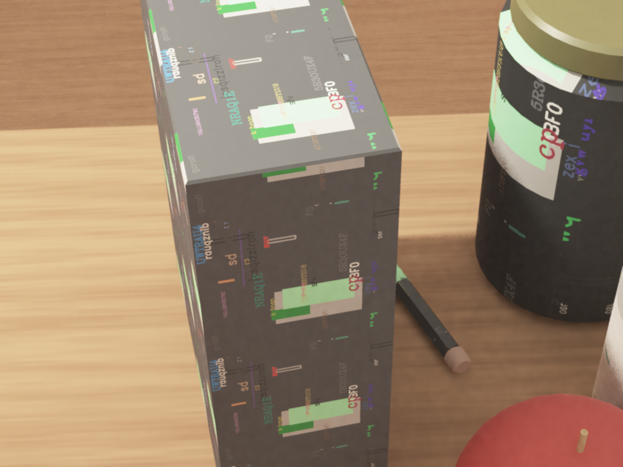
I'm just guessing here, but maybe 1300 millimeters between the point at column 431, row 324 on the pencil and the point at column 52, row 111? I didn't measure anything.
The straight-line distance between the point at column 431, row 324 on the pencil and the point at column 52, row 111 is 1607 millimeters.
